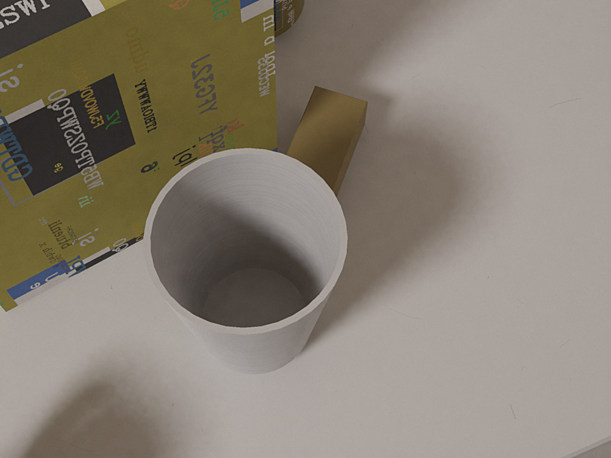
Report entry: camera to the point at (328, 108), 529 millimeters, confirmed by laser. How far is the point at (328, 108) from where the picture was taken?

Relative to the camera, the point at (328, 108) sits at a depth of 529 millimeters.

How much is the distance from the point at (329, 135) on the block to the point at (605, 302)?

Straight-line distance, the point at (329, 135) on the block to the point at (605, 302): 180 millimeters.

